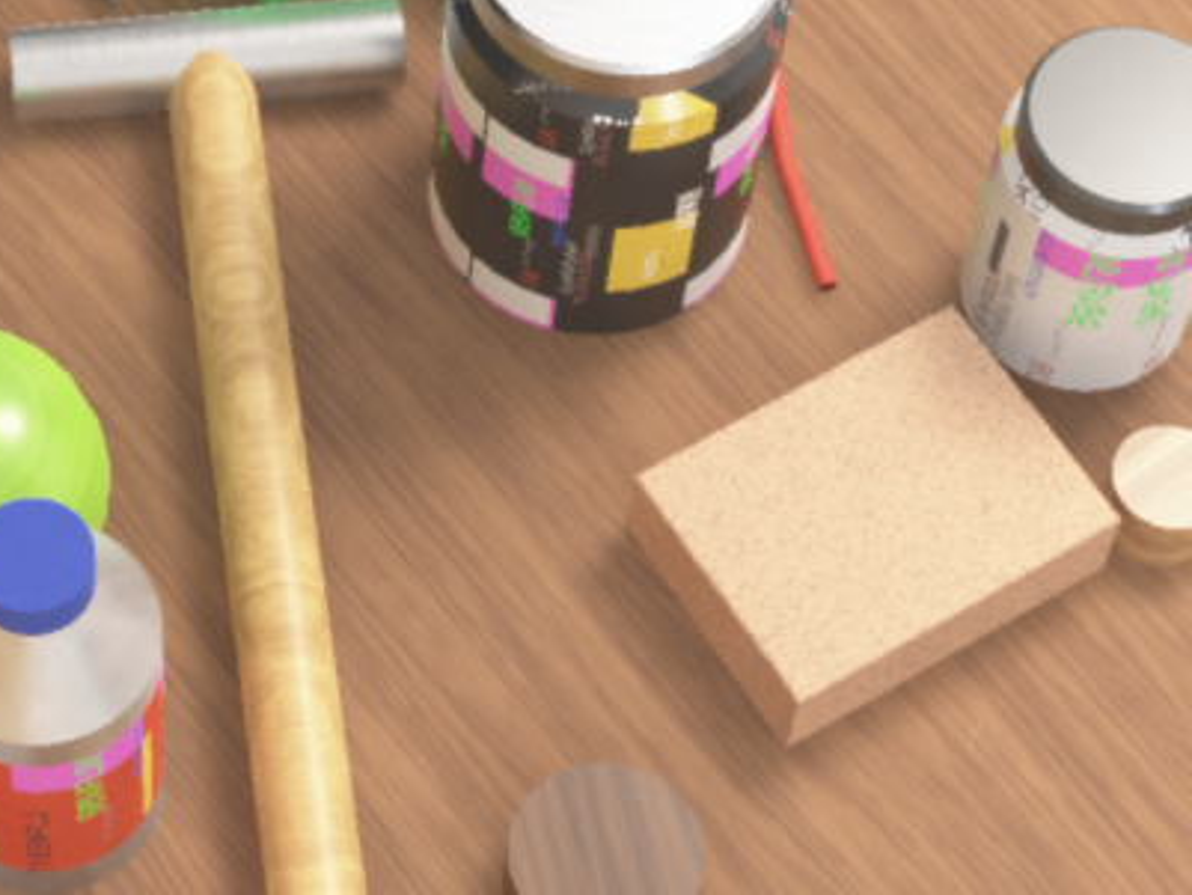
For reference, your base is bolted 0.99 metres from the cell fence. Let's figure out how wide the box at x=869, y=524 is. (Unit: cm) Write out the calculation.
Depth ≈ 118.2 cm
Edge pixels: (697, 620), (1043, 422)
Apparent span = √((1043 − 697)² + (620 − 422)²) = 399 px
Focal length ≈ 4480 px
Physical span = depth × apparent span / focal length = 118.2 × 399 / 4480 = 10.5 cm
